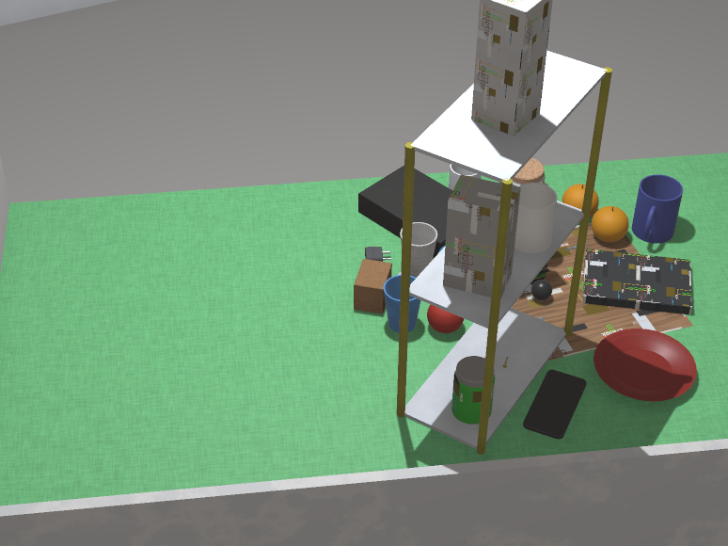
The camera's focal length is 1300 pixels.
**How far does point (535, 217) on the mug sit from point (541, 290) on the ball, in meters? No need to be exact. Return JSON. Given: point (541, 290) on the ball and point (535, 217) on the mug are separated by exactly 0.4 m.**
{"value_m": 0.4}

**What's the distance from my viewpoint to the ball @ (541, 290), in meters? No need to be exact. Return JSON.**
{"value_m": 2.5}

